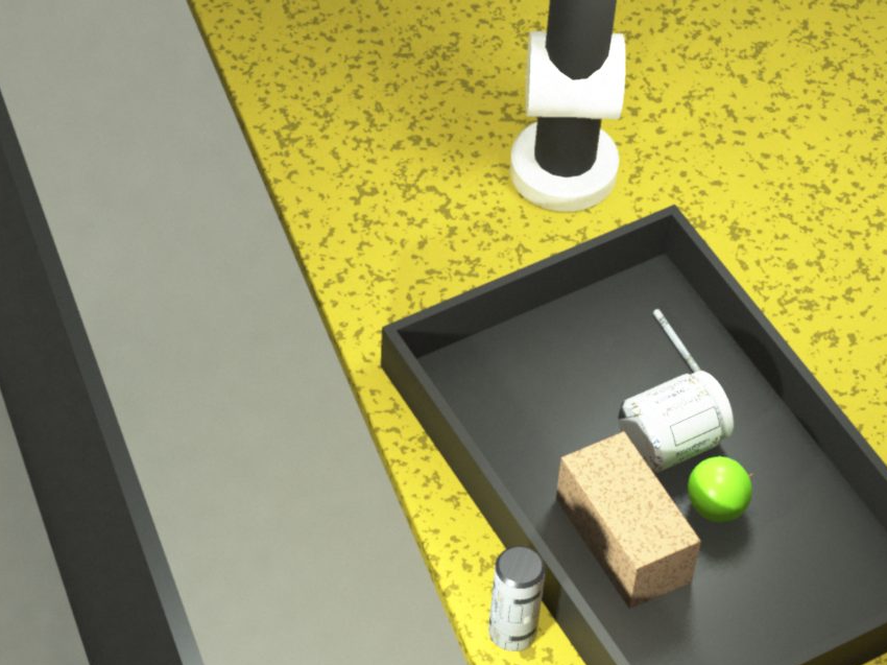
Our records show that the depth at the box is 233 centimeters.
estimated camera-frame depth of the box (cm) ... 233
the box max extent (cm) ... 15
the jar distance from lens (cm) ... 240
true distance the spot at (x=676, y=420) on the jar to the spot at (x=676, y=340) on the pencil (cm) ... 15
